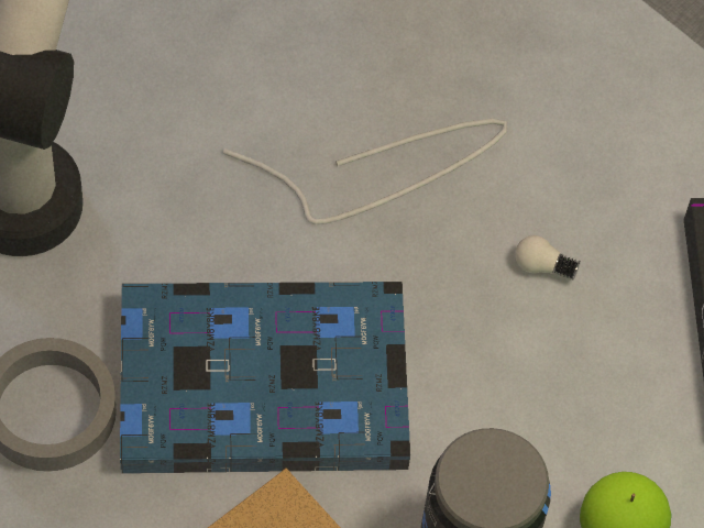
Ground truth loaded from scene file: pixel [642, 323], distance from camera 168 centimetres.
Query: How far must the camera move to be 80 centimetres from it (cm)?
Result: 88
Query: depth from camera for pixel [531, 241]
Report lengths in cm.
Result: 168
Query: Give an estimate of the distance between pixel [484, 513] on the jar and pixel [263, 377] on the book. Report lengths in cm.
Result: 20
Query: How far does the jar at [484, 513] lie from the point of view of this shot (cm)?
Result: 149
